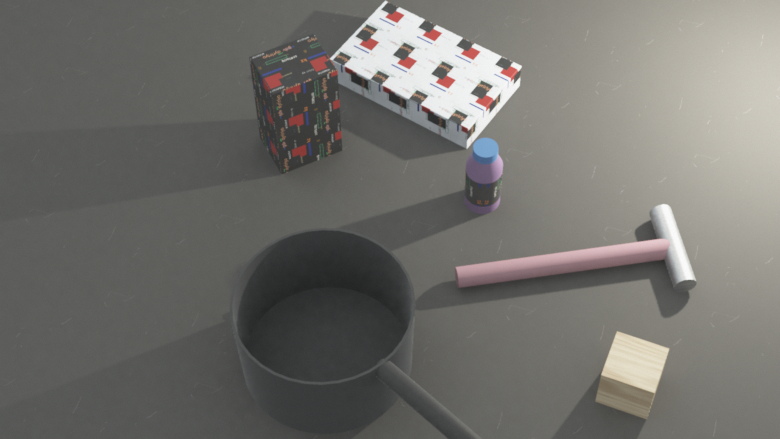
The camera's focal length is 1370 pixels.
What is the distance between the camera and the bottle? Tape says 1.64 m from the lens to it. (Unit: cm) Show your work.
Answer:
Distance = 164.0 cm (from the question)
So the depth is 164.0 cm.
